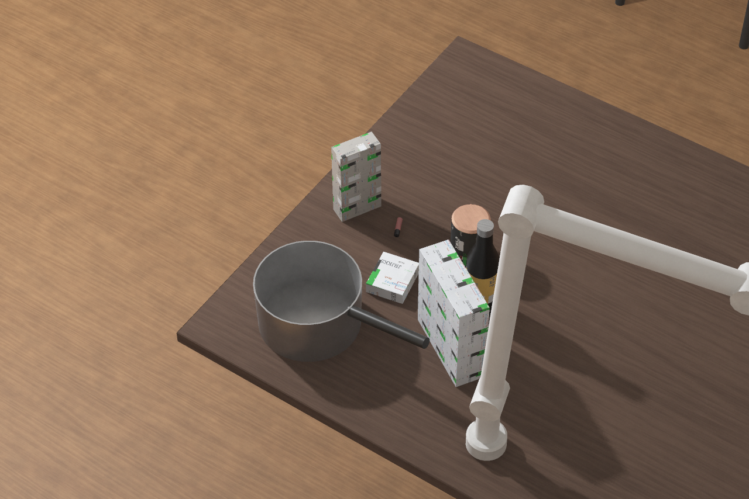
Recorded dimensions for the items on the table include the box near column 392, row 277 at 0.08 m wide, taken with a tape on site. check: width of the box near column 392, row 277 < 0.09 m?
Yes
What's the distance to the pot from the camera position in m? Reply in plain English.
The depth is 3.25 m.
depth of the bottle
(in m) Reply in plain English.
3.12 m from the camera.
